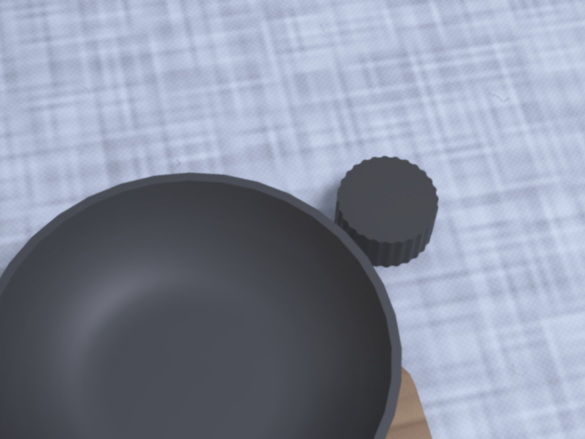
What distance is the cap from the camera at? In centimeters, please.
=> That's 44.7 centimetres.
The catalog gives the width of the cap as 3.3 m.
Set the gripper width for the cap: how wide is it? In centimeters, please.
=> About 3.3 centimetres, going by the photo. Is 3.3 m a typo?
